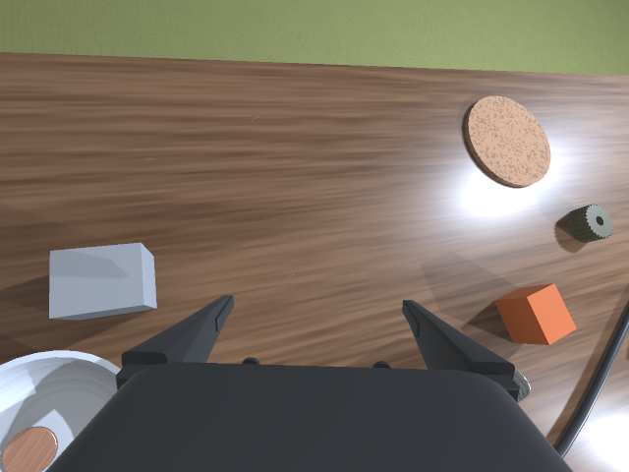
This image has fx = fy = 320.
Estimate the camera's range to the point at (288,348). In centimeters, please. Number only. 20.9
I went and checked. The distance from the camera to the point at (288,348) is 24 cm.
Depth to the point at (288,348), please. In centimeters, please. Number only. 24
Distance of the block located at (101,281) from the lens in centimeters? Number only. 18.3
